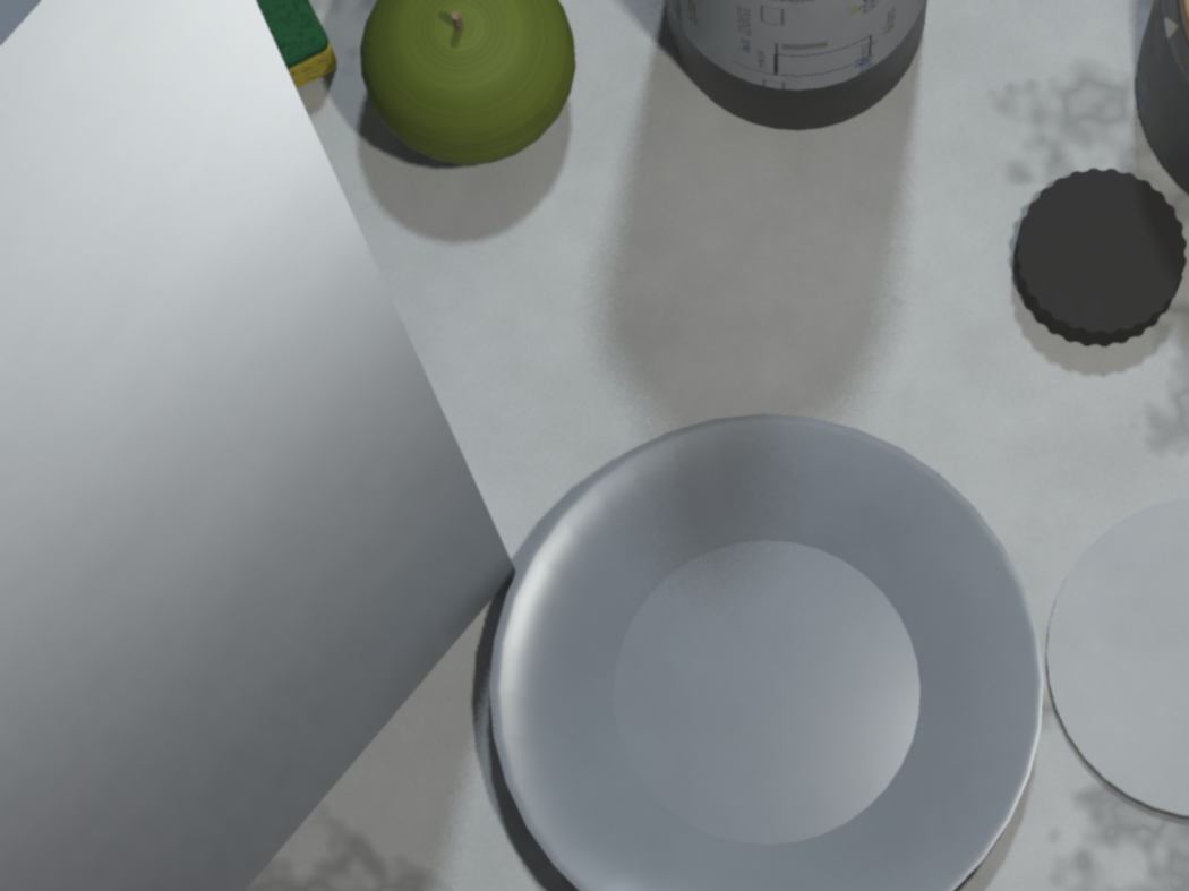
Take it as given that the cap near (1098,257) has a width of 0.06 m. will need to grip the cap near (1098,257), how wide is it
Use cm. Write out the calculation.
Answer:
Physical size = 6.0 cm (your figure)
Answer: 6.0 cm
